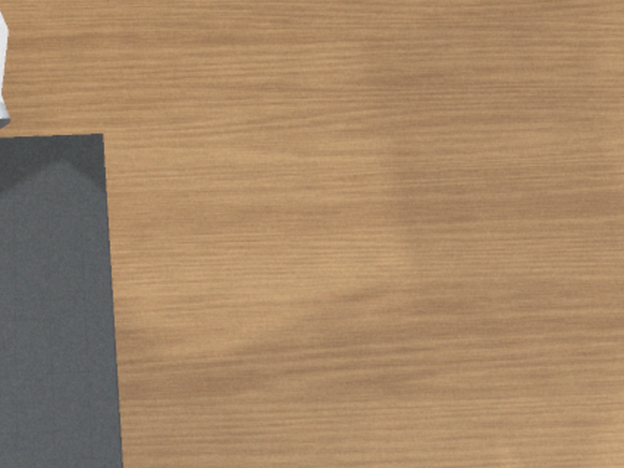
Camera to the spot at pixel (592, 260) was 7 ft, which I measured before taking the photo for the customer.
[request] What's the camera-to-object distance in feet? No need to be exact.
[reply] 7 ft
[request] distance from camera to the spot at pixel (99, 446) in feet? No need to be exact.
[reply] 4 ft
